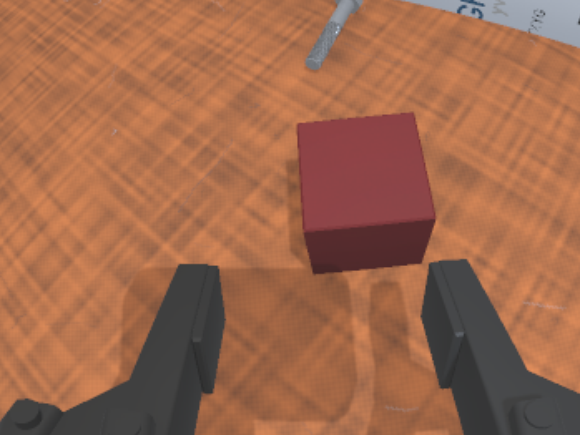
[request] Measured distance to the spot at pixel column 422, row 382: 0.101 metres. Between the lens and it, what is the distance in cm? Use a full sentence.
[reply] The range from the camera to the spot at pixel column 422, row 382 is 10.1 centimeters.
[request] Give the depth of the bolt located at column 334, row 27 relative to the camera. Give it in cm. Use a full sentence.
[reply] The camera sees the bolt located at column 334, row 27 at a depth of 14 centimeters.
